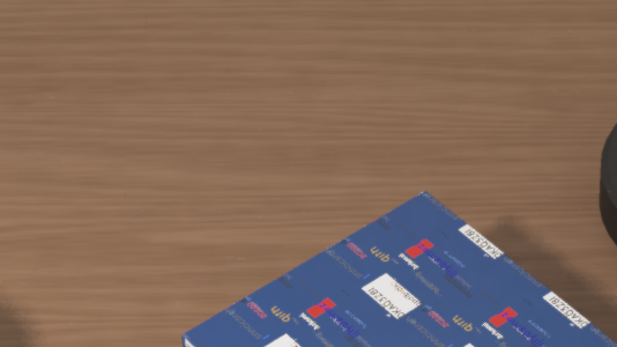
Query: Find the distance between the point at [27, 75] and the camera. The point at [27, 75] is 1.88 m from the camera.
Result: The z-distance from the camera to the point at [27, 75] is 1.88 m.
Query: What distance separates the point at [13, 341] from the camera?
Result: Along the camera's viewing axis, the point at [13, 341] is 1.69 m out.
